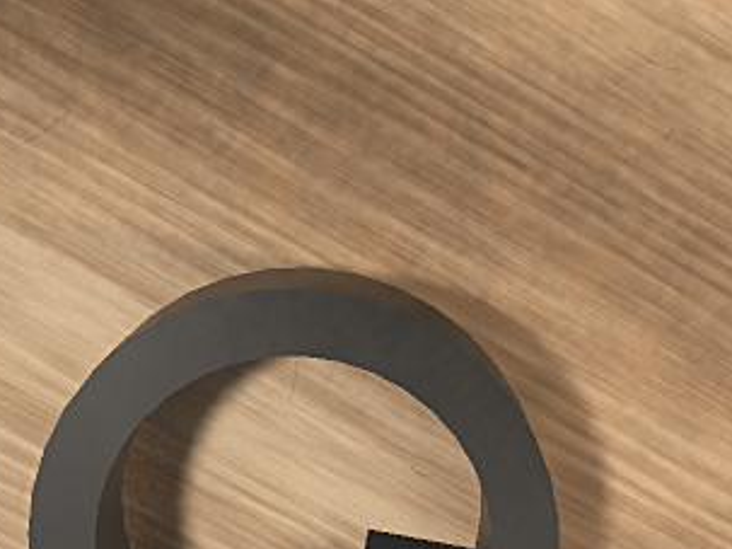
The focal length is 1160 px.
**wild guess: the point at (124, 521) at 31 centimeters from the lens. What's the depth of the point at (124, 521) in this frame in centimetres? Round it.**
approximately 25 centimeters

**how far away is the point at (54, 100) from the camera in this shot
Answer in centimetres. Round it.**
approximately 23 centimeters

